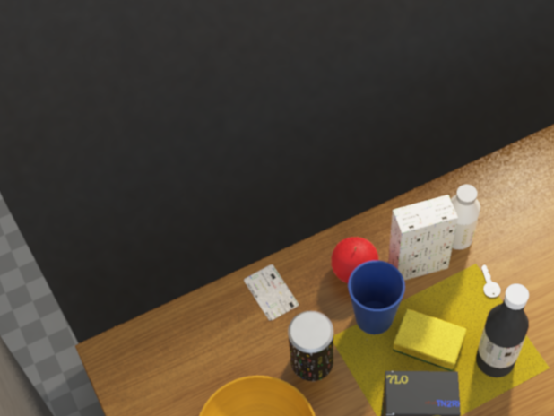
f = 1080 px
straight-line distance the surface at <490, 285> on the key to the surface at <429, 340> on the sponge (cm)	15
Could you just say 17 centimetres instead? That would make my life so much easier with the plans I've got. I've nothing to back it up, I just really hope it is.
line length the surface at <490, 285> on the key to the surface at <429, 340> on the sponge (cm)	15
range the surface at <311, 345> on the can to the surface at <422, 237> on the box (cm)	24
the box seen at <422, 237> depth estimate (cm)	162
